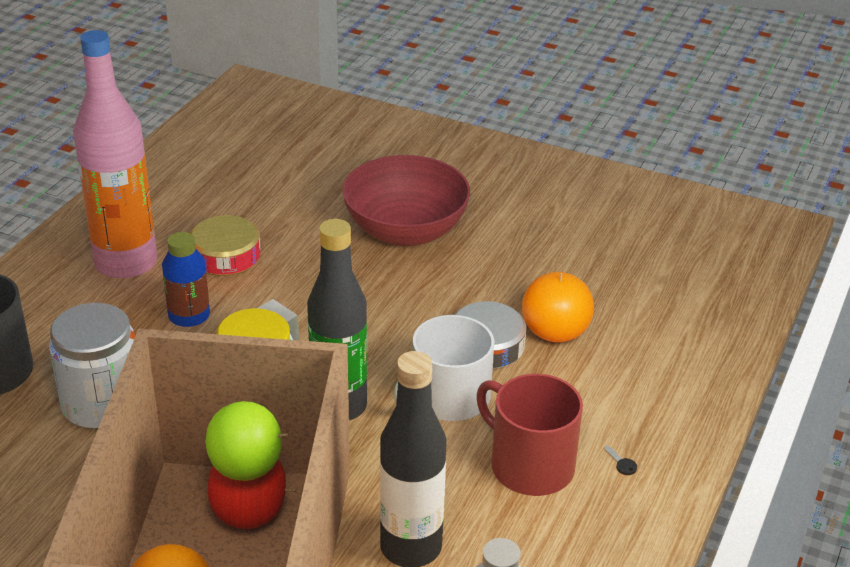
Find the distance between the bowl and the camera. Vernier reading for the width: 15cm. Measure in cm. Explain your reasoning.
Physical size ≈ 15.0 cm, as given
Edges: (344, 200), (467, 200)
Size in the image = 467 - 344 = 123 px
Focal length ≈ 1370 px
Distance = focal length * physical size / size in the image = 1370 * 15.0 / 123 = 167.1 cm
